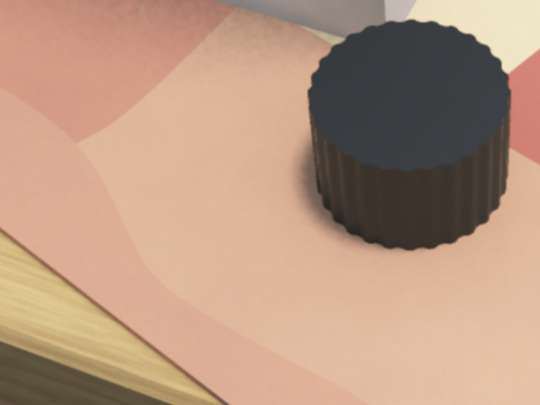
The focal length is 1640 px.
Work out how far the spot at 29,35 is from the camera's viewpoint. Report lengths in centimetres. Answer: 33.9 cm.
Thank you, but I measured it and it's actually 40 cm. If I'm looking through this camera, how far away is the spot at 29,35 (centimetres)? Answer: 40 cm.
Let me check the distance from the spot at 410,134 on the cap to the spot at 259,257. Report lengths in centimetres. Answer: 4.4 cm.
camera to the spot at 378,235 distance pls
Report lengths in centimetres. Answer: 34.9 cm.
